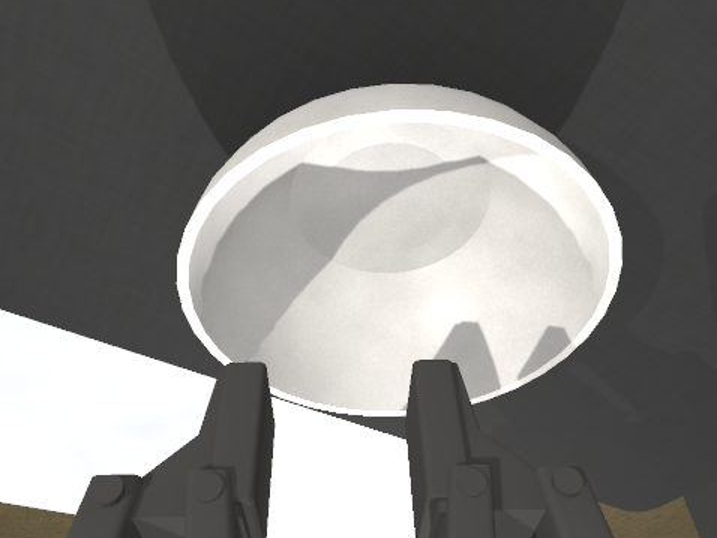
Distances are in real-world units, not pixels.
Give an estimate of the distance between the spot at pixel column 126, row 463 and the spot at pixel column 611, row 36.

Roughly 0.292 m

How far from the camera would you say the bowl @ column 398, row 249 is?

Roughly 0.21 m

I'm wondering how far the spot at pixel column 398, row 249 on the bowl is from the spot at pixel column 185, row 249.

Roughly 0.081 m

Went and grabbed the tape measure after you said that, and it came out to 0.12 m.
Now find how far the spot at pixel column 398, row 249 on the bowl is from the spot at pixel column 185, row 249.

0.12 m

